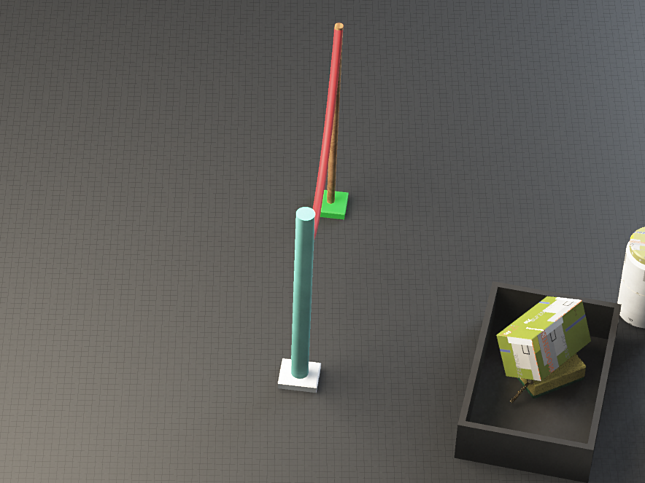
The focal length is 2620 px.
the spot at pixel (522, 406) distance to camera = 394cm
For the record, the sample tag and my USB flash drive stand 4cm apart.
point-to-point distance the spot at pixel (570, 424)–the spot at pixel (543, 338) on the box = 14cm
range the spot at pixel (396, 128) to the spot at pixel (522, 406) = 64cm
